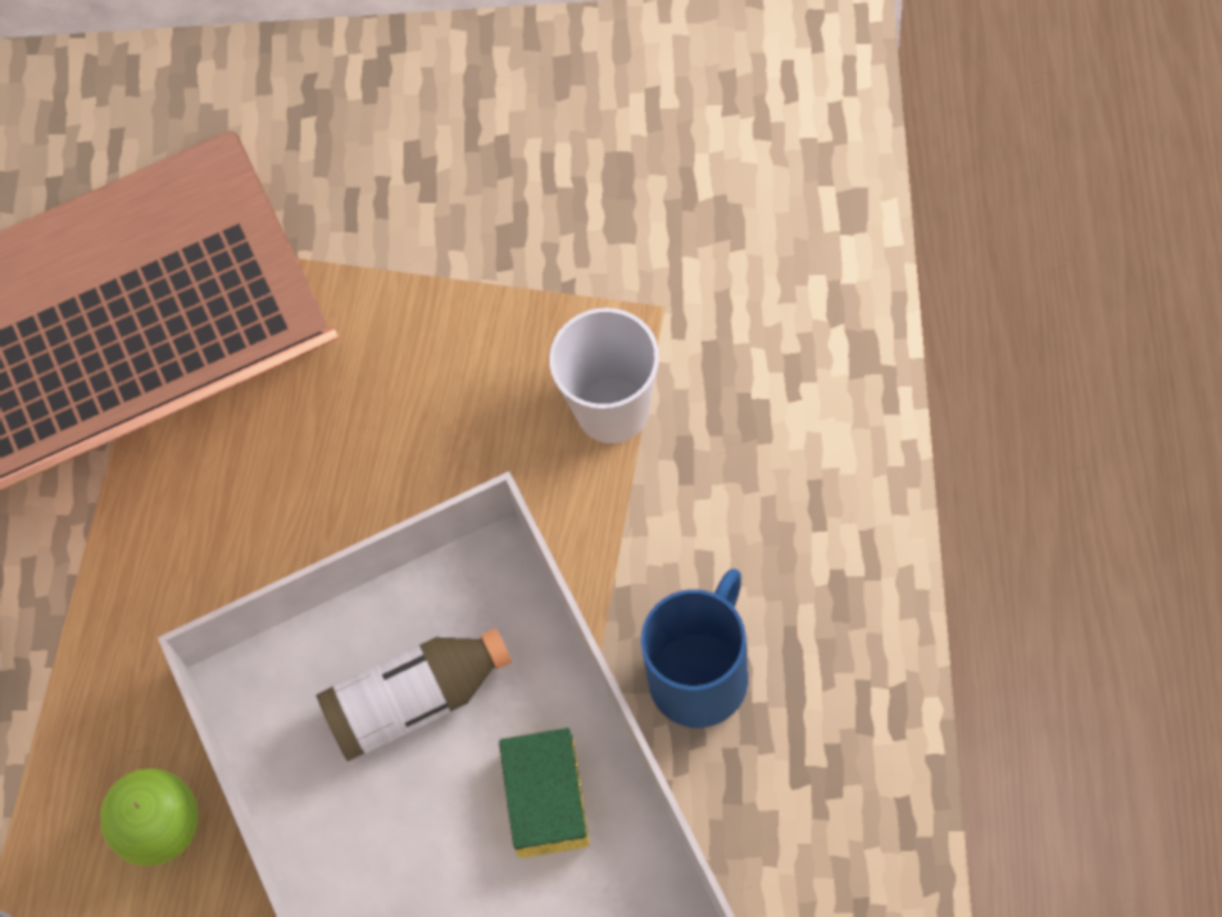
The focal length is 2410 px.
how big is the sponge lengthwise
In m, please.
~0.09 m
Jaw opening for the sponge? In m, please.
~0.06 m
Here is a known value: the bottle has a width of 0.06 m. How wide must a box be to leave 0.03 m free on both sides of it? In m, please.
0.12 m
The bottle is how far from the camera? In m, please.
~1.92 m
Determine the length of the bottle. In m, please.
~0.15 m
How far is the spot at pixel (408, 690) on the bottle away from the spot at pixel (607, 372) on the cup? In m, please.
~0.34 m
